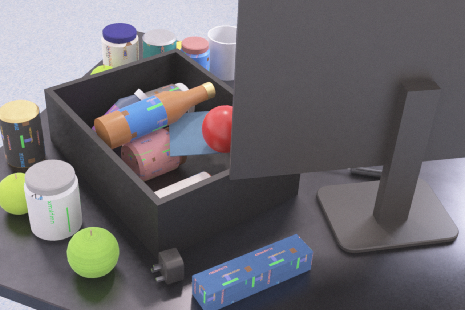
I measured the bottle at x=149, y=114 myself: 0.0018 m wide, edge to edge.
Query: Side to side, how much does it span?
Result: 0.0018 m can't be right. It looks like about 0.058 m.
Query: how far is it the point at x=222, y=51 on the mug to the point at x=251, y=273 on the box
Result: 0.64 m
